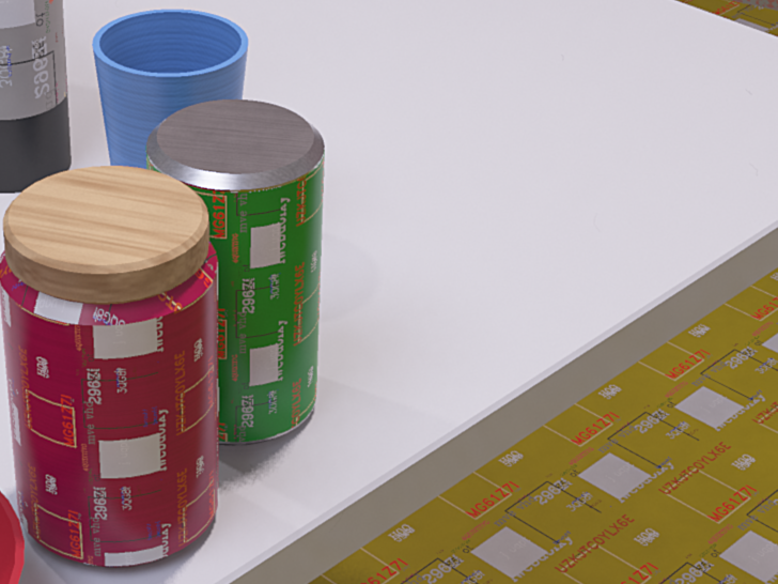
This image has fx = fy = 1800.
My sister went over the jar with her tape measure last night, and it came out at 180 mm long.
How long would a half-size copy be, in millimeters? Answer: 90 mm
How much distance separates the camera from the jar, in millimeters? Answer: Approximately 752 mm
